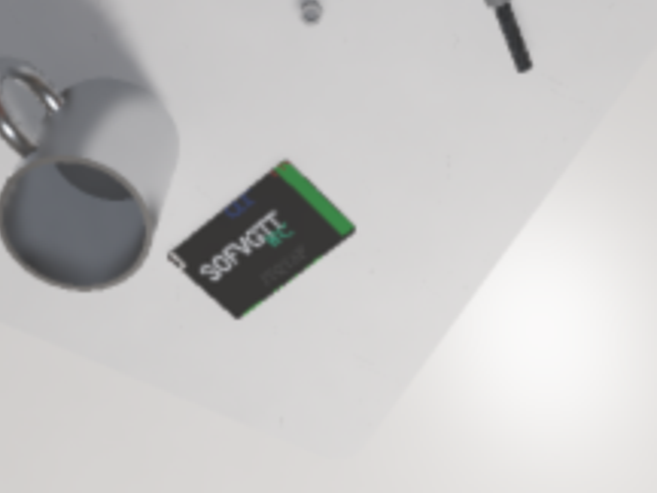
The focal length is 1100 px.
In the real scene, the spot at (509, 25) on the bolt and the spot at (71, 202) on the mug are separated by 22.2 cm, point to point.
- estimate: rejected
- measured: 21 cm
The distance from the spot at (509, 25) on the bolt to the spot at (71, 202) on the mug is 21 cm.
